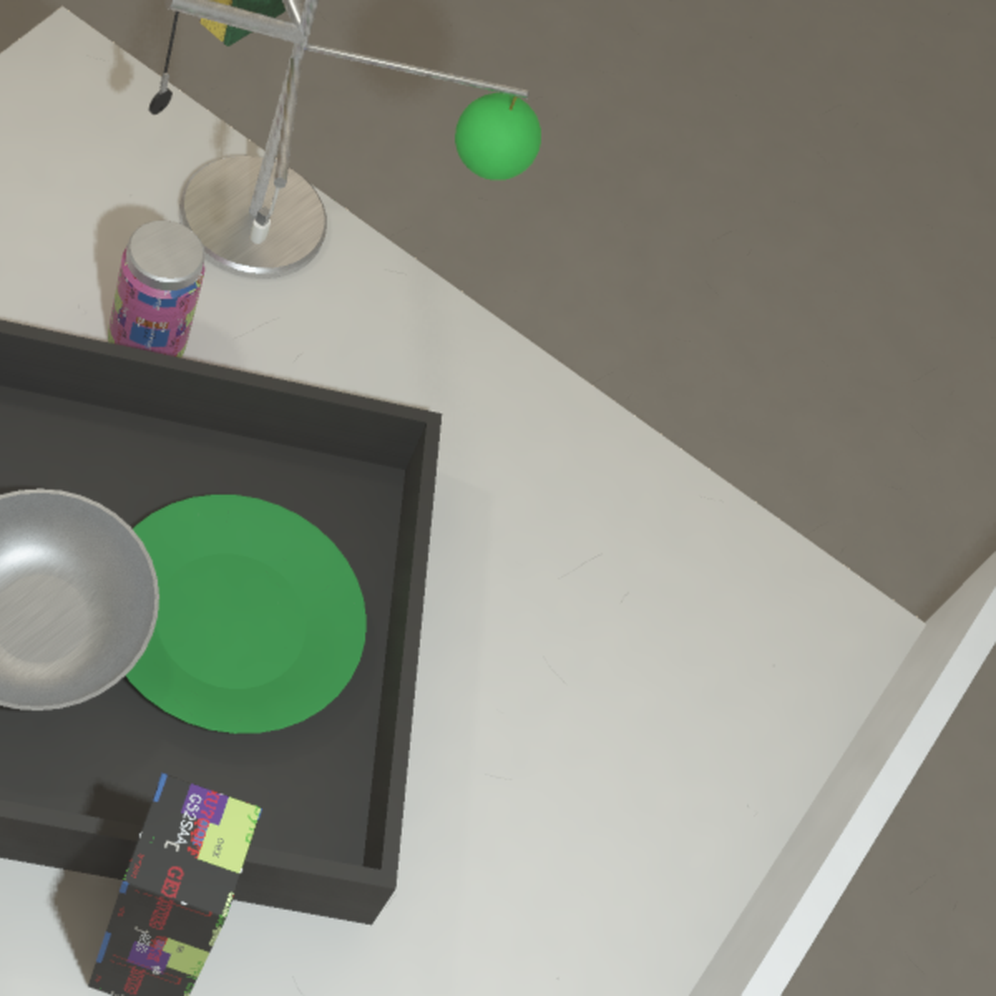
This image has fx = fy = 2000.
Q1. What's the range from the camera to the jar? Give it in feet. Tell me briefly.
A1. It's about 5.1 ft away.

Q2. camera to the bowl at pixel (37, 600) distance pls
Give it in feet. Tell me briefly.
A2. Depth: 4.9 ft.

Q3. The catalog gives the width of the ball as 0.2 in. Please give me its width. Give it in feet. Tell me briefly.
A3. That 0.2 in doesn't fit this picture. I'd estimate 0.2 ft.

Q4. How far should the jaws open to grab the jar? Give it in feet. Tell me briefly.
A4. Close to 0.2 ft.

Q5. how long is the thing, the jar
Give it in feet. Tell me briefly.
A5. About 0.4 ft.

